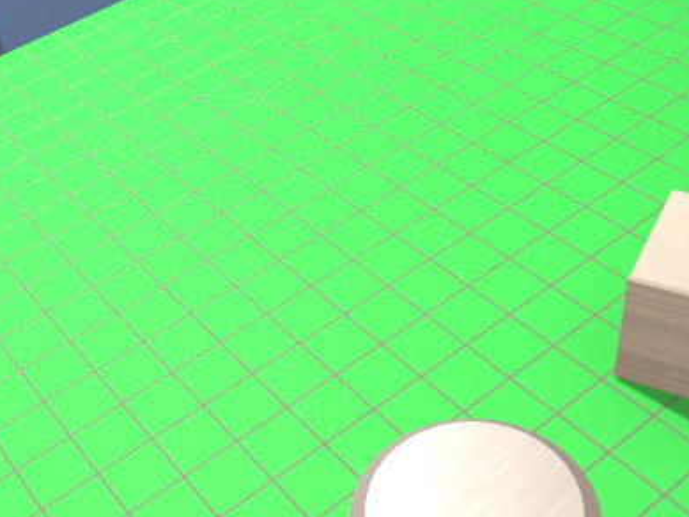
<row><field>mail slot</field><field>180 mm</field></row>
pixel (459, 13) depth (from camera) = 620 mm
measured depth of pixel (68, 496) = 372 mm
